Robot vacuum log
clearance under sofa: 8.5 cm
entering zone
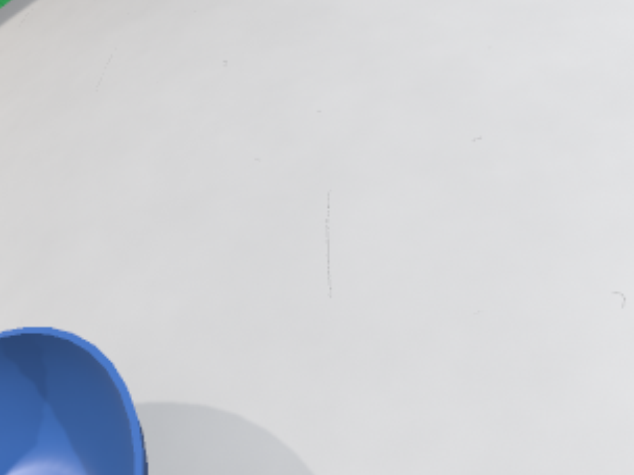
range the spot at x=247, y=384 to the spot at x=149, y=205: 12.9 cm
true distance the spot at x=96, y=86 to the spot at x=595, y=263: 35.7 cm
